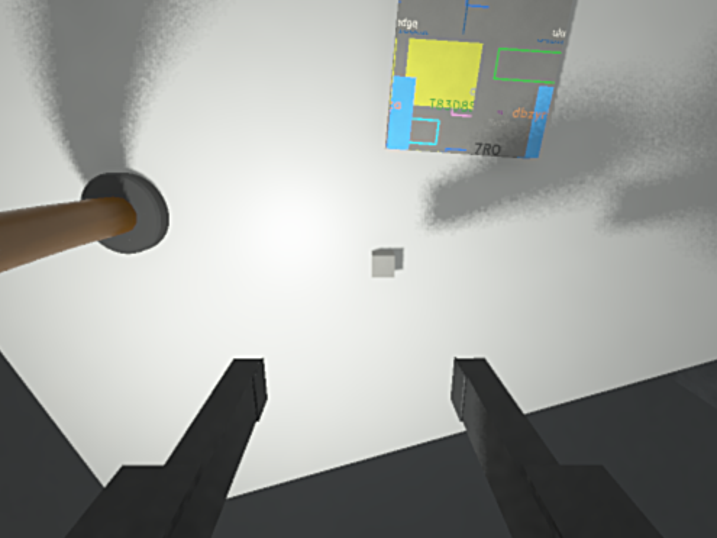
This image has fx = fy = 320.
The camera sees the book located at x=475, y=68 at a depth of 12.2 inches.
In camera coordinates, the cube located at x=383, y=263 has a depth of 14.1 inches.
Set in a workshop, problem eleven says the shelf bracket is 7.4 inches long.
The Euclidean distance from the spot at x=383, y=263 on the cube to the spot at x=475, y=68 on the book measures 8.2 inches.
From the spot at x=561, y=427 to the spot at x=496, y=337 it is 49.9 inches.
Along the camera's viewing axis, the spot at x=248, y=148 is 13.7 inches out.
